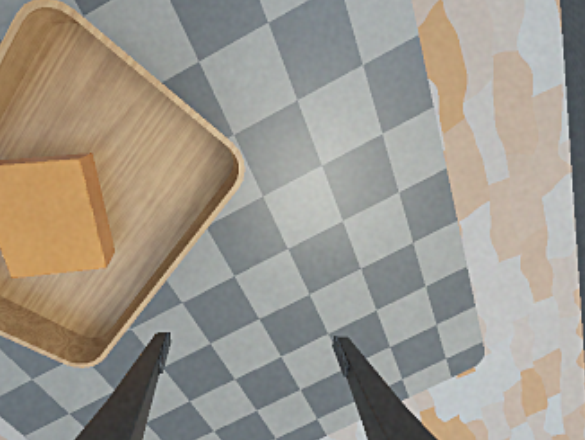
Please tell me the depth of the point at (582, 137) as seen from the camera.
49.6 cm
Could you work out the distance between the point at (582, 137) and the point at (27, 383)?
67.6 cm
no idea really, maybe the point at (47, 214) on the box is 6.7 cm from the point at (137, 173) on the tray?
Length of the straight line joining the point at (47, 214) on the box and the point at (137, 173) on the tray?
6.4 cm
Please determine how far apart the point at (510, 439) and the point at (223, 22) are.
56.9 cm
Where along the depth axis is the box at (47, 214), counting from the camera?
19.1 cm
